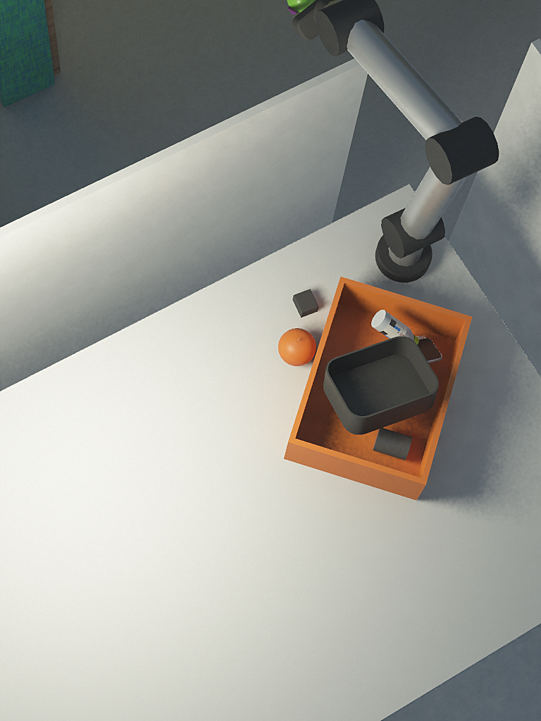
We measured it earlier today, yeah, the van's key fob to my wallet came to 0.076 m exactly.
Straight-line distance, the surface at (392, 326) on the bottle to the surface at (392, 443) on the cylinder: 0.25 m.
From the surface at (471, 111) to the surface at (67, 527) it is 2.14 m.
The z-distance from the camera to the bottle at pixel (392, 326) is 3.15 m.
